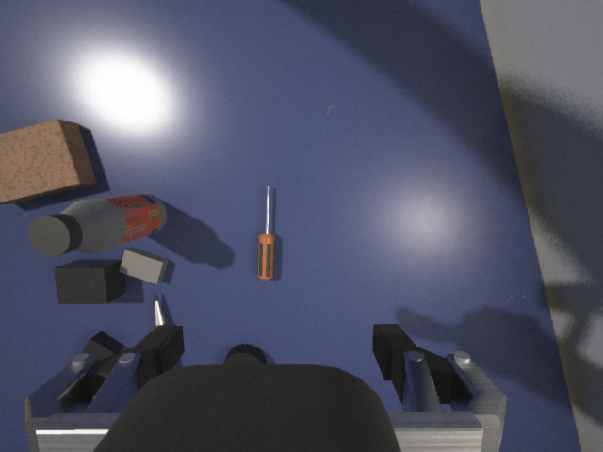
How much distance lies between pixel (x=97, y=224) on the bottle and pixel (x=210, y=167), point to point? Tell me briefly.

approx 0.135 meters

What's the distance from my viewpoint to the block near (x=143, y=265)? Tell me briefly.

Close to 0.352 meters.

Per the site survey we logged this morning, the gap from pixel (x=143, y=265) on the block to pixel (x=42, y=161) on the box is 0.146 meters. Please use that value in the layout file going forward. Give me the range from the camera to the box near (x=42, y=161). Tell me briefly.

Depth: 0.323 meters.

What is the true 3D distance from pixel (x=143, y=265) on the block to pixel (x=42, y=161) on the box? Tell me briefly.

Based on your figure, 0.146 meters.

